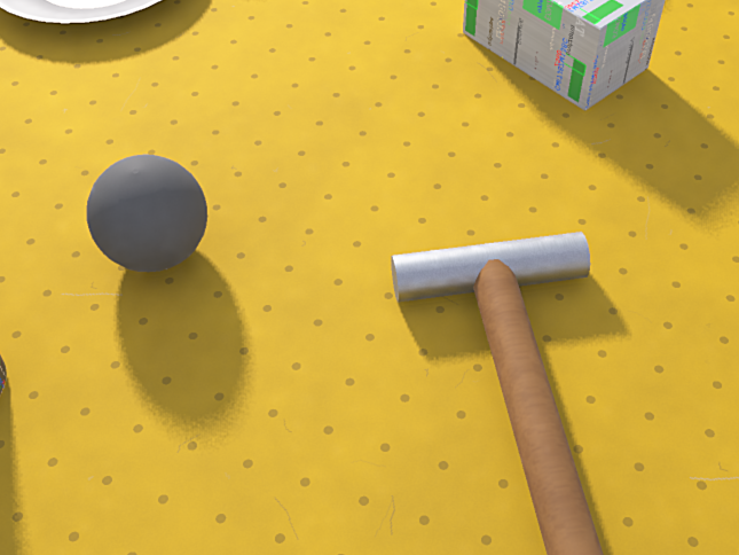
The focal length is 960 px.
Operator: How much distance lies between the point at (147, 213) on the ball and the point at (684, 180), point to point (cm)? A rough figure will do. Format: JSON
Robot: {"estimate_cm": 33}
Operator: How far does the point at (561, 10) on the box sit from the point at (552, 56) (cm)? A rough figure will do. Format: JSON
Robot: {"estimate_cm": 4}
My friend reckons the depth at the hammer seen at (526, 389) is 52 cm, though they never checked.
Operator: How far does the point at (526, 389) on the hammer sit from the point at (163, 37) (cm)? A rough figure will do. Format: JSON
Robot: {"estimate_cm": 40}
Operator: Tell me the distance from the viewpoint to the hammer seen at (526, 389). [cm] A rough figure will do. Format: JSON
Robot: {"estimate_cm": 48}
